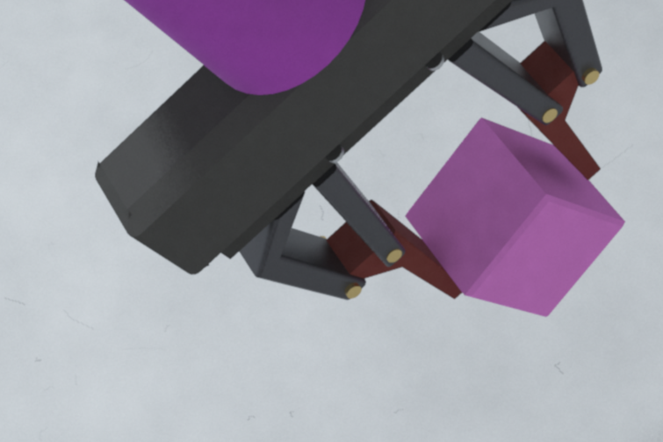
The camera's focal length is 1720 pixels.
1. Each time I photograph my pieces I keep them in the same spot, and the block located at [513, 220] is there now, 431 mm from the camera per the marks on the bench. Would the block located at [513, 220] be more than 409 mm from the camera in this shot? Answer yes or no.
yes
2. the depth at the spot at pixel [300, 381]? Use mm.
about 604 mm
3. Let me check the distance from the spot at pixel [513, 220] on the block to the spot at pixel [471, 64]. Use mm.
about 55 mm
